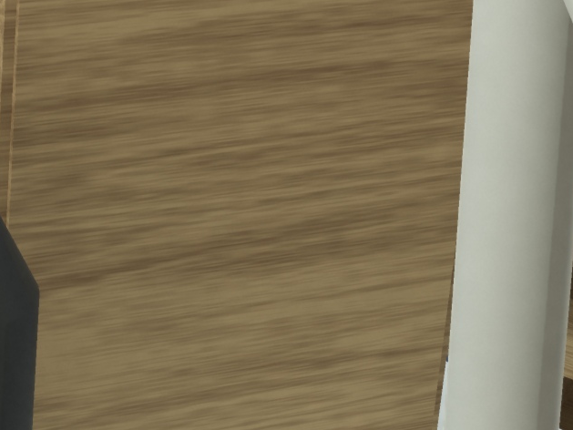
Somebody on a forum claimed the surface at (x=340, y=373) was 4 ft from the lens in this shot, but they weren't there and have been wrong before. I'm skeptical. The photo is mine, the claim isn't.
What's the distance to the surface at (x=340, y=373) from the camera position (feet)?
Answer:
5
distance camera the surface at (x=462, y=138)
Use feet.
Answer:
5
